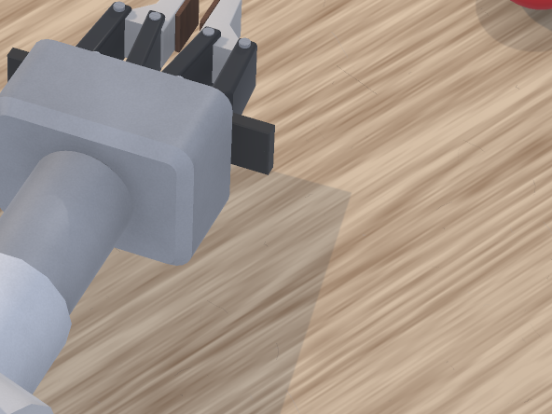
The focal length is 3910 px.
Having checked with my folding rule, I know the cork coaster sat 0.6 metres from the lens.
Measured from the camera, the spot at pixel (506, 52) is 1.99 metres away.
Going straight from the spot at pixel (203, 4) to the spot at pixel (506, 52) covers 0.16 metres.
